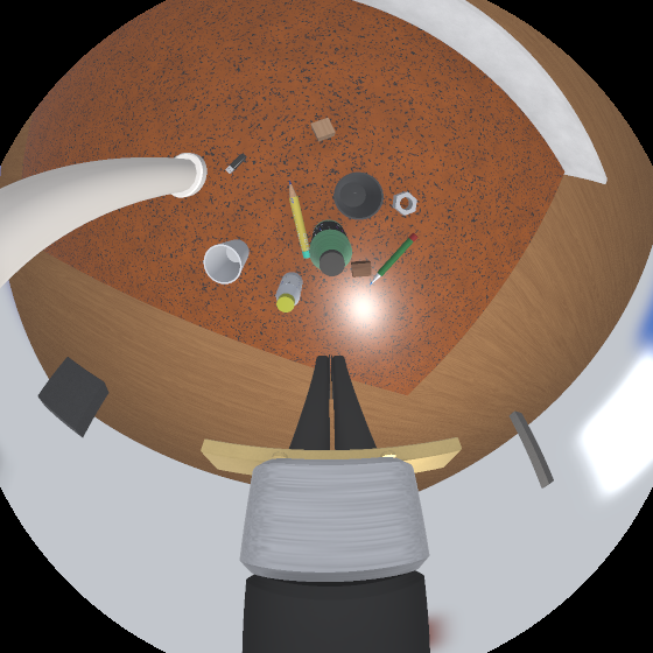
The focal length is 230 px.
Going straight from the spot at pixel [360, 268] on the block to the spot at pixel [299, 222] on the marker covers 0.145 m.
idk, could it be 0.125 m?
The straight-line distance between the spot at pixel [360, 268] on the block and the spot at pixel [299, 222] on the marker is 0.145 m.
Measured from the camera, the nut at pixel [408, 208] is 0.354 m away.
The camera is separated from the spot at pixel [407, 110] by 0.25 m.
